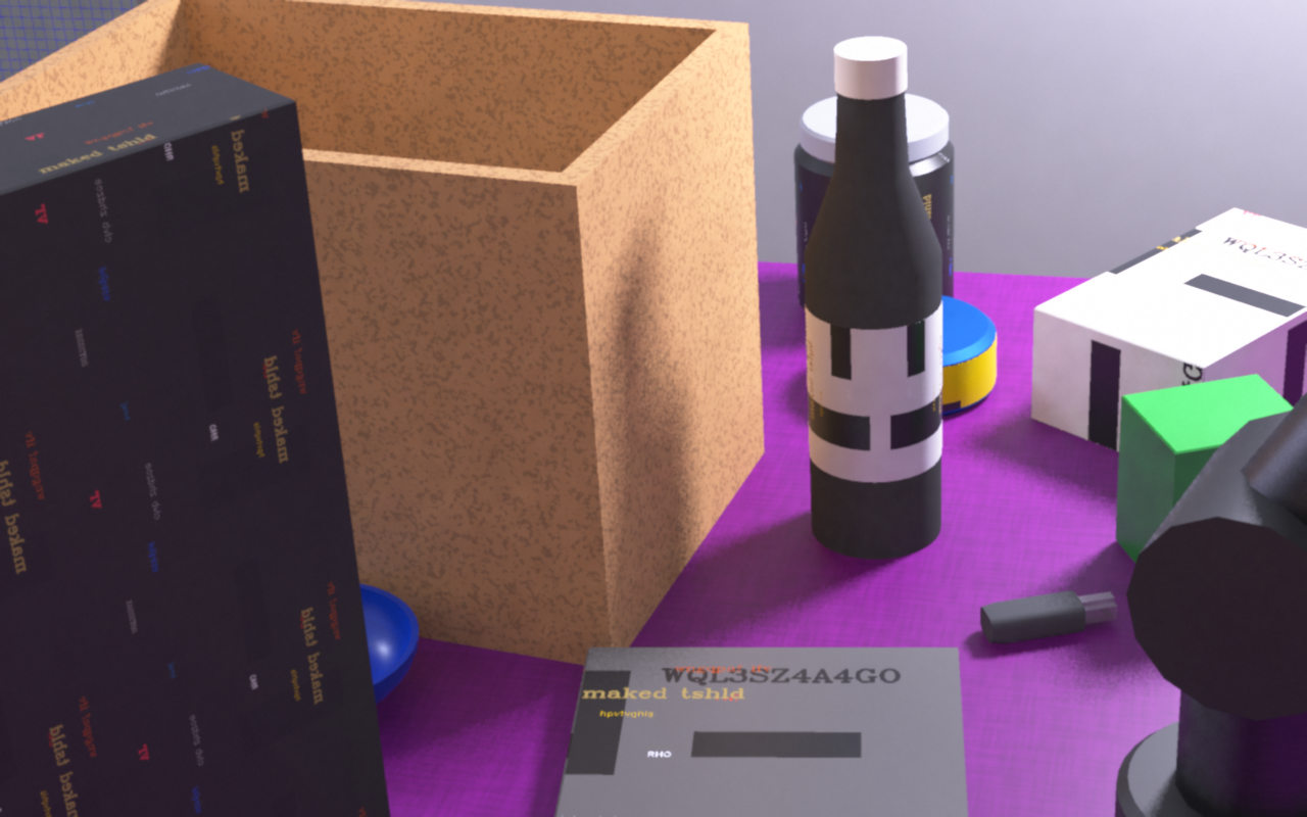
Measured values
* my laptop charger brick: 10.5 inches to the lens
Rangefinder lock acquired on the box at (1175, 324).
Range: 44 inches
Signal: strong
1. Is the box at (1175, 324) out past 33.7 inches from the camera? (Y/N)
Y
